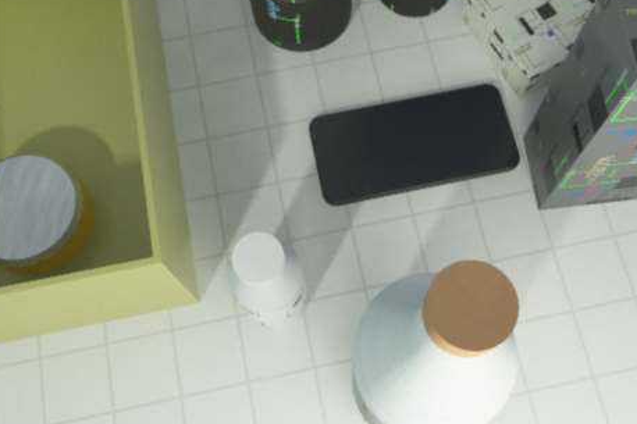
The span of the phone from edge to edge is 7.3 centimeters.
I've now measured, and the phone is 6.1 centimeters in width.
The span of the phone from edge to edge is 6.1 centimeters.
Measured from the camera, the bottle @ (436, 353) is 23 centimeters away.
